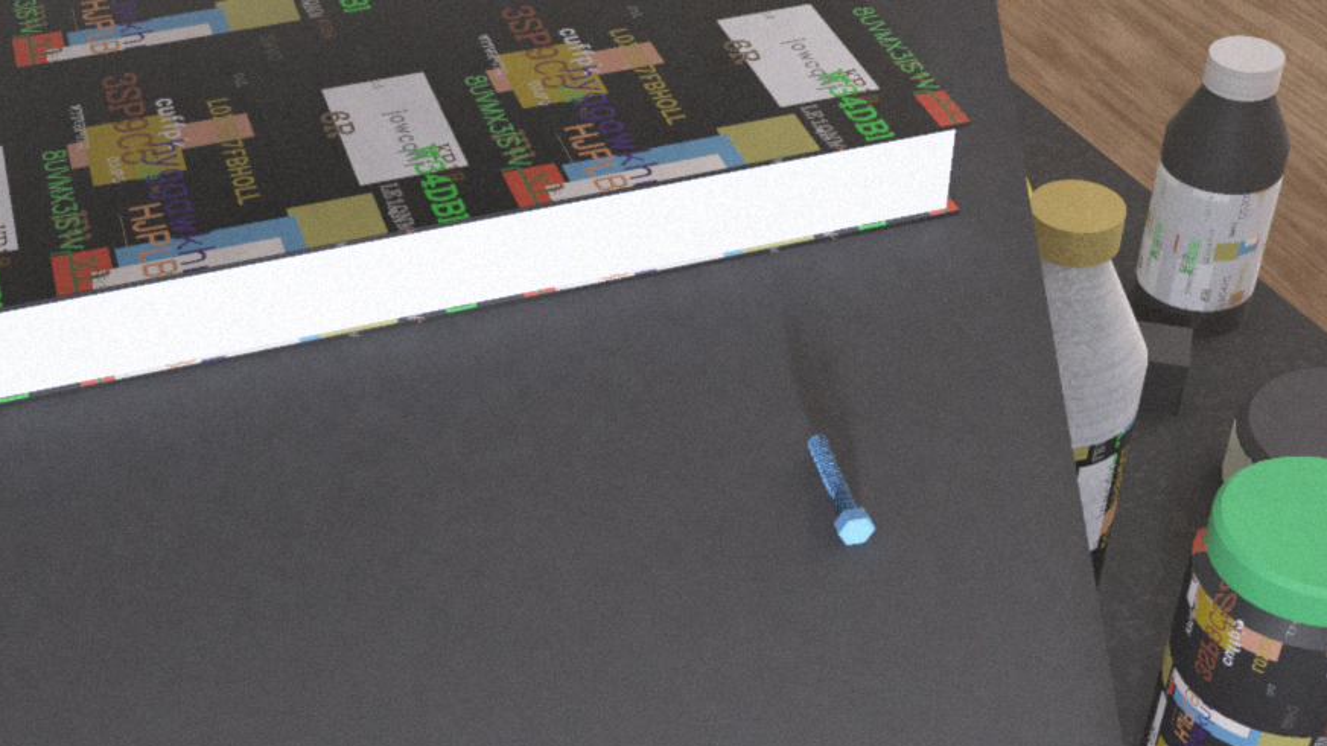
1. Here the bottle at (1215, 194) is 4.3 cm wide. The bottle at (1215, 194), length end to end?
10.8 cm.
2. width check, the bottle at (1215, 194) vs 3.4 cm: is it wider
Yes.
